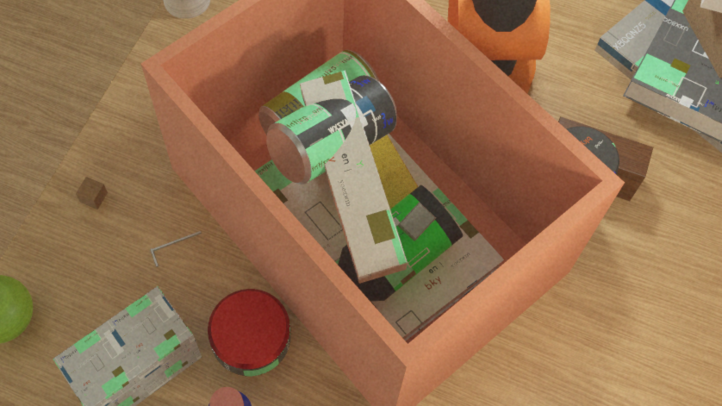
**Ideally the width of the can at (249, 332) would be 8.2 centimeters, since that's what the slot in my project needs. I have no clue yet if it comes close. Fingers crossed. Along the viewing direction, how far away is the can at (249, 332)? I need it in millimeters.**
976 mm.

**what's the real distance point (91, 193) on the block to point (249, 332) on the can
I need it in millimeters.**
245 mm.

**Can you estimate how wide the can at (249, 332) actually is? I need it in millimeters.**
85 mm.

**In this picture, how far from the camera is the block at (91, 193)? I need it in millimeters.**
1070 mm.

